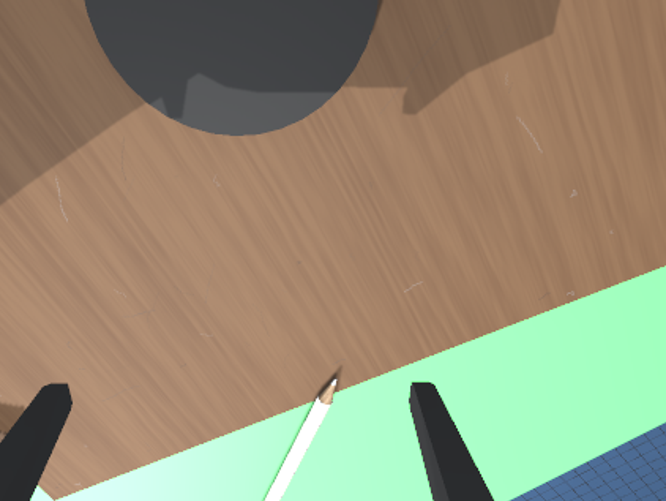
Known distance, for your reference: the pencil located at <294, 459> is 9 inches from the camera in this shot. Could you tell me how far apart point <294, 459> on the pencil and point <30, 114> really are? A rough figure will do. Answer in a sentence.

I get 6 inches.

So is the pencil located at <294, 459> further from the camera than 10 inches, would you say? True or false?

False.

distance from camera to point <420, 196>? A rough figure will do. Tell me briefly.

7 inches from the camera.

